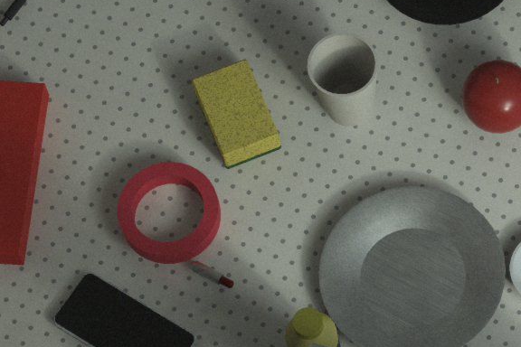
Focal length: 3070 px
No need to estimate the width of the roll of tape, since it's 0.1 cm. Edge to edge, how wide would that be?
It looks closer to 0.1 metres, so I'd double-check that 0.1 cm.
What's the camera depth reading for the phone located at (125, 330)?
3.2 metres
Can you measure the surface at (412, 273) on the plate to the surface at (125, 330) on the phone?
0.3 metres
